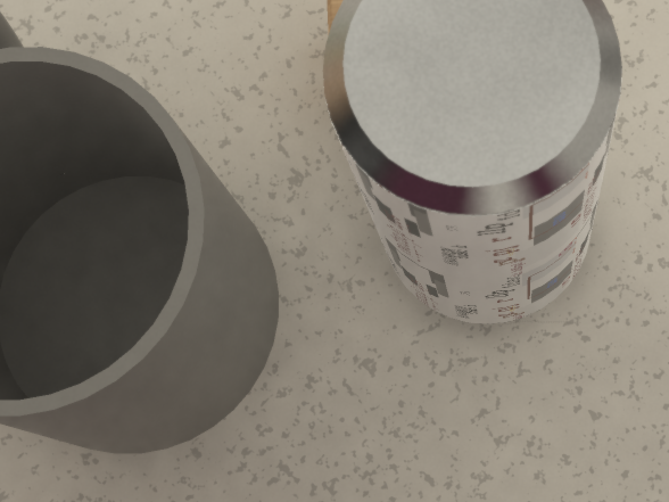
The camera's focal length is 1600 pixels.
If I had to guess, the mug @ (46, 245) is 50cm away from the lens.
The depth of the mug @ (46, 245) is 41.6cm.
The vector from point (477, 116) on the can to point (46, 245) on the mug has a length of 17.2cm.
